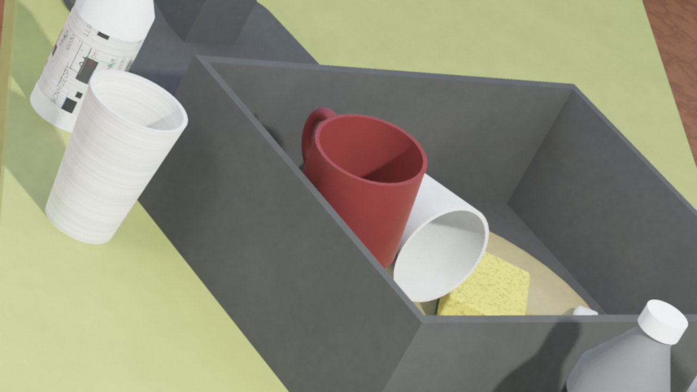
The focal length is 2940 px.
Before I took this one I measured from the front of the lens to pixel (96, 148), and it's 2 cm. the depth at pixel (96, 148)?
That 2 cm doesn't fit this picture. I'd estimate 2 metres.
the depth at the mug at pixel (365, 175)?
2.1 metres
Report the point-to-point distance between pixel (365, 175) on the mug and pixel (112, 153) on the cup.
0.2 metres
